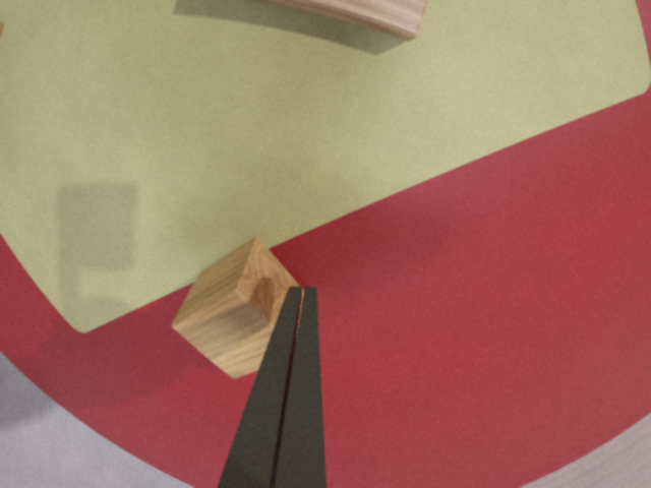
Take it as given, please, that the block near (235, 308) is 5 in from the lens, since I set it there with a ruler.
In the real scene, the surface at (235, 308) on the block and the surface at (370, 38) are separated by 5 in, point to point.
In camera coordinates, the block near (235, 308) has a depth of 5 in.
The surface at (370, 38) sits 4 in from the camera.
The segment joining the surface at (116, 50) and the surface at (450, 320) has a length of 9 in.
